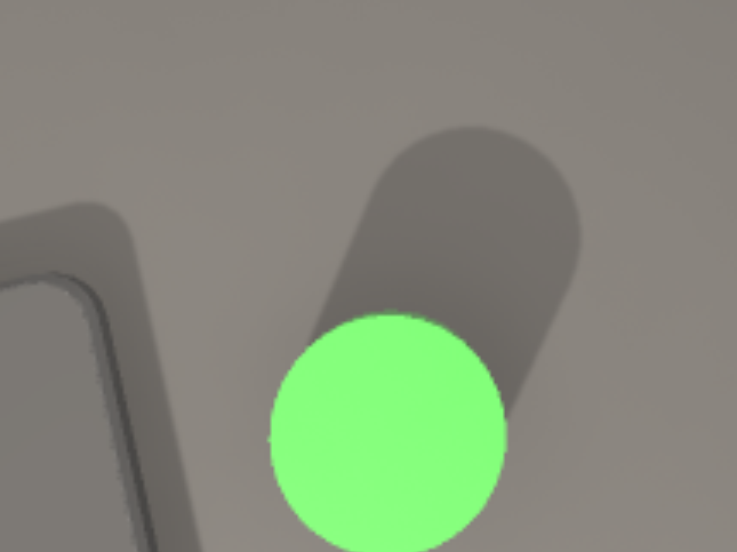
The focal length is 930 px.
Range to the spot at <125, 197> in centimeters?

18.6 cm

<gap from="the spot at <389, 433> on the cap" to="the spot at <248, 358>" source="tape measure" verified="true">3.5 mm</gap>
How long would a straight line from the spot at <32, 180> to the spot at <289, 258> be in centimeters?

5.3 cm

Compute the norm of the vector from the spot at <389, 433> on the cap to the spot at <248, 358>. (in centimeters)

That 3.5 mm doesn't fit this picture. I'd estimate 3.5 cm.

